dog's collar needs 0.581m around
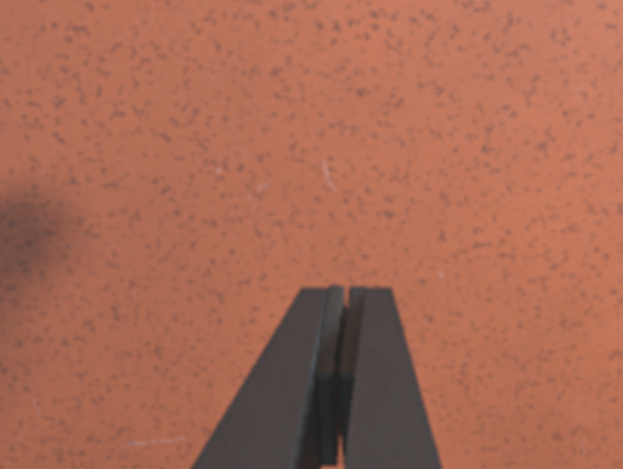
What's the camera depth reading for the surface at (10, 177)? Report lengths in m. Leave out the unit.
0.233
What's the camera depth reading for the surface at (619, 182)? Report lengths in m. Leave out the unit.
0.222
